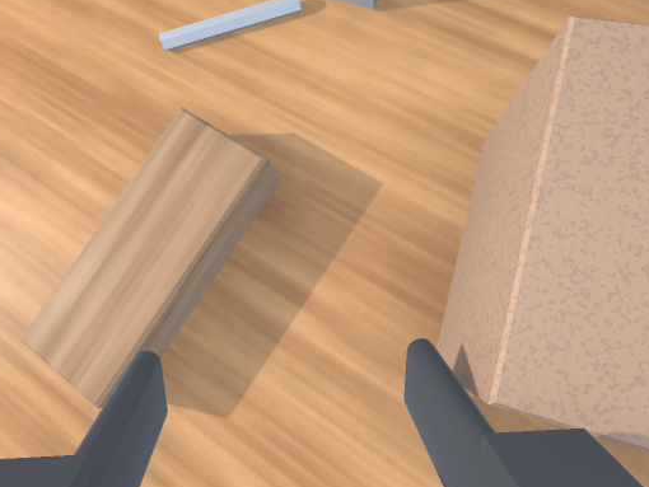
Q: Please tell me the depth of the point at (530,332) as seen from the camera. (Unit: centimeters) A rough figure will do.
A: The camera is 8cm from the point at (530,332).
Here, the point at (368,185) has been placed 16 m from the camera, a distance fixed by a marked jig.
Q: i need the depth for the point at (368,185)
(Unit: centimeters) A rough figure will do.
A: Roughly 16cm. The 16 m figure must have the wrong number or unit.
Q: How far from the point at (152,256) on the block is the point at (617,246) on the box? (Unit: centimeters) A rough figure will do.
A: roughly 12cm
